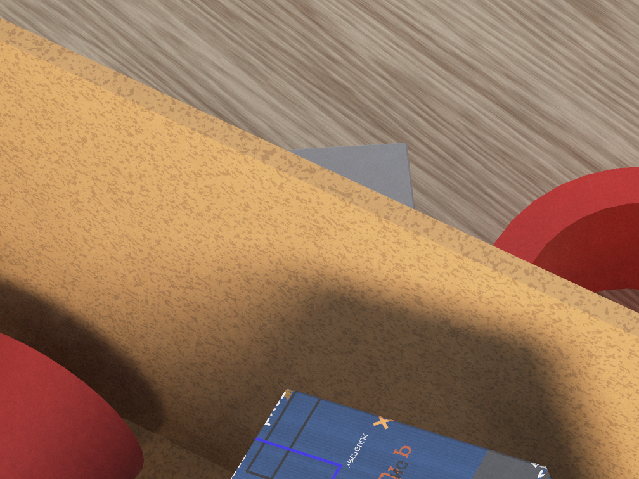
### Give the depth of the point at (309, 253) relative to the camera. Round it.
20 in

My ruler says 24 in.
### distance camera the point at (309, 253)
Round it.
24 in

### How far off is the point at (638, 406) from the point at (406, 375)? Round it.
3 in

